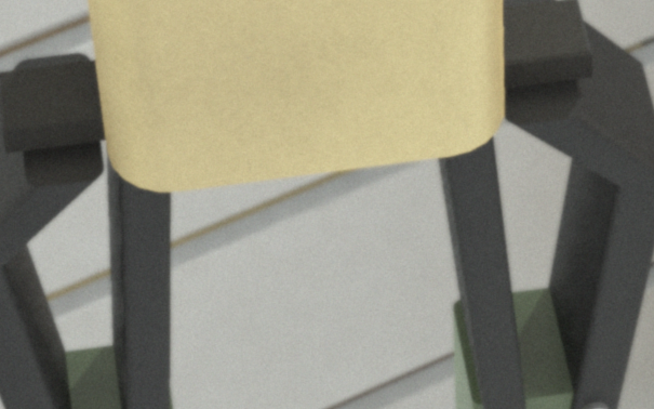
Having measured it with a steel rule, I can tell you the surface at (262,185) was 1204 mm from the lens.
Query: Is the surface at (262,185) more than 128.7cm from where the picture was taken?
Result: No
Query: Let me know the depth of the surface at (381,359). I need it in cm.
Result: 128.1
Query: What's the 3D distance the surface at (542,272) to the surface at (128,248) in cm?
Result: 80.8
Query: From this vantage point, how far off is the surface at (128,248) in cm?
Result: 49.4
